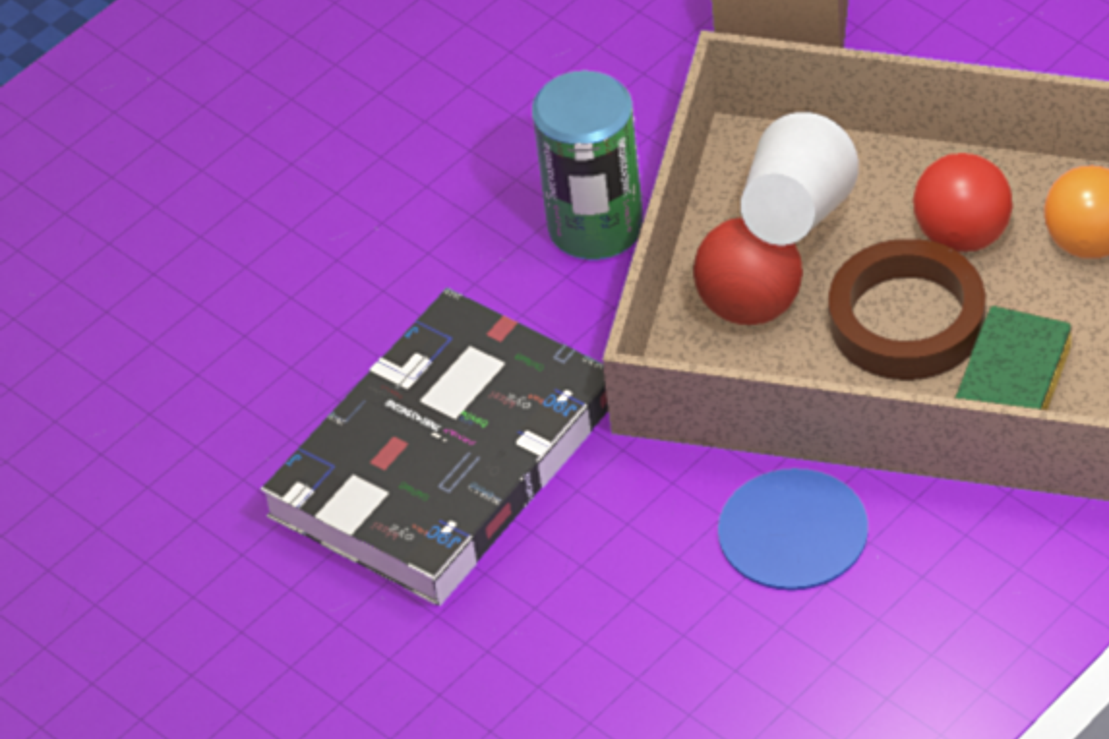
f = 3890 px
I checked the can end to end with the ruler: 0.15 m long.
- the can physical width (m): 0.08
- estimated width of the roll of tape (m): 0.12
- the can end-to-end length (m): 0.15
